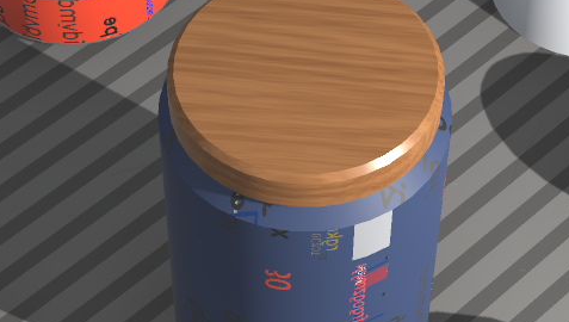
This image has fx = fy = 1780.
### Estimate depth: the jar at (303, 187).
0.499m from the camera.

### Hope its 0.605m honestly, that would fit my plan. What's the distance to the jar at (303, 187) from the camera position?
0.499m, roughly.

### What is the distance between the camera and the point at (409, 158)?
The depth is 0.509m.

